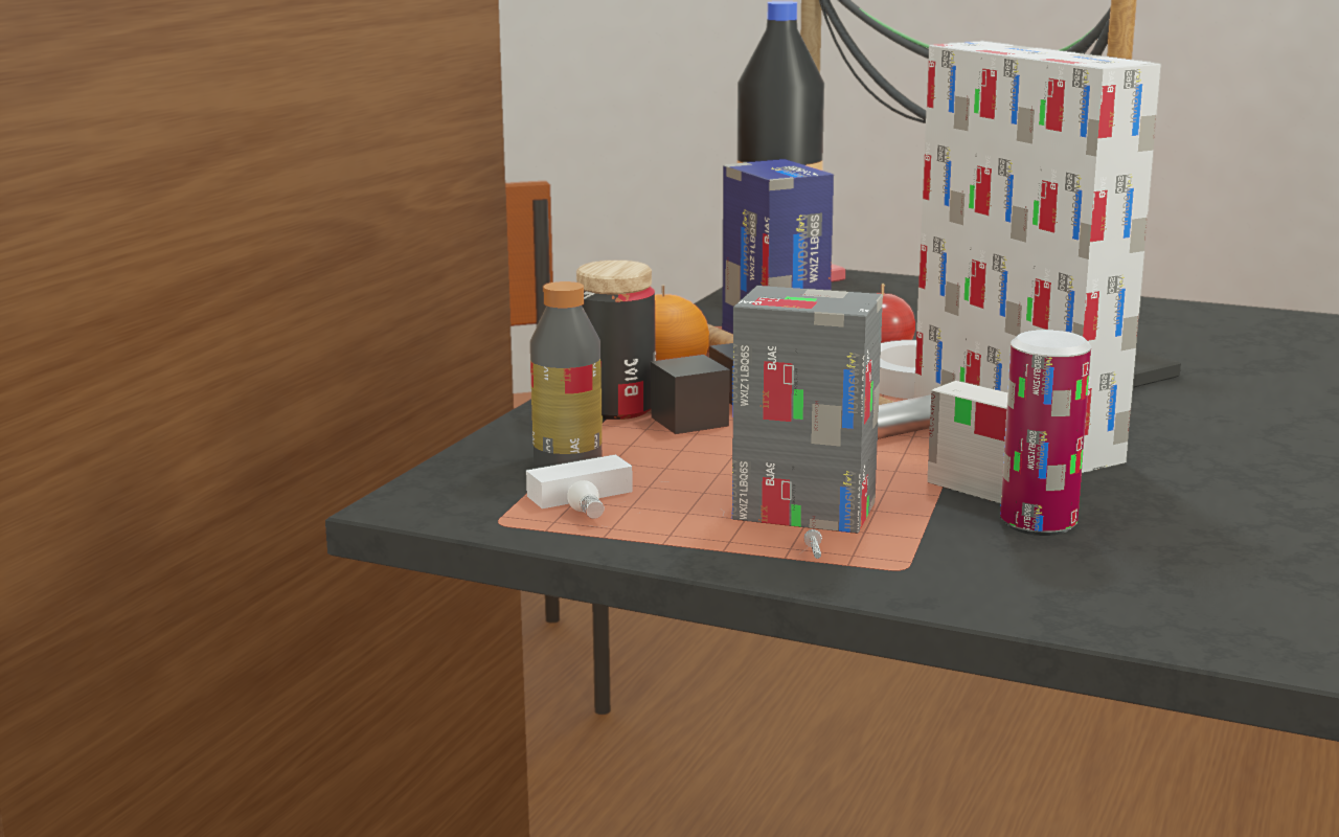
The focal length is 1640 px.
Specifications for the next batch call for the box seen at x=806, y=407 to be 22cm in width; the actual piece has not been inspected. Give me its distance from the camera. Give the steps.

True size ≈ 10.1 cm
Endpoints: (732, 406), (878, 412)
Apparent size = √((878 - 732)² + (412 - 406)²) = 146 px
Distance from the camera = focal length · true size / apparent size = 1640 · 10.1 / 146 = 113.5 cm
